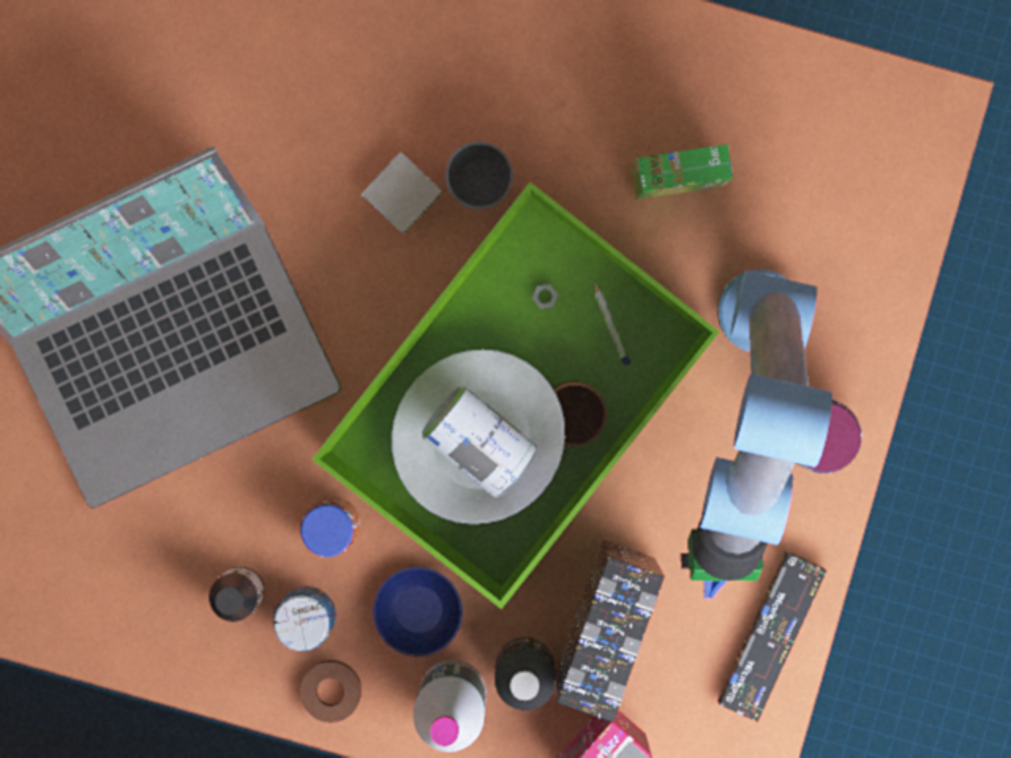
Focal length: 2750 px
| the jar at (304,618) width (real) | 0.07 meters |
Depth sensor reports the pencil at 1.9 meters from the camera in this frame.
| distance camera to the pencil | 1.9 meters |
